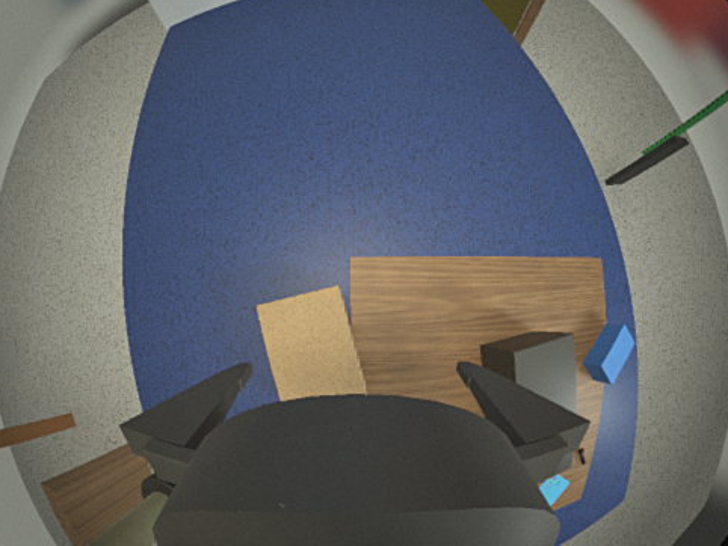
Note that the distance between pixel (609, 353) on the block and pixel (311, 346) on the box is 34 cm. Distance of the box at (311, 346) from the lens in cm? Around 23.7 cm.
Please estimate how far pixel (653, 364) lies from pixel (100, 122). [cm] Around 459.4 cm.
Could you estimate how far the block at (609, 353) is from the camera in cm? Around 24.2 cm.
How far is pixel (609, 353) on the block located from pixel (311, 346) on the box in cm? 34 cm.
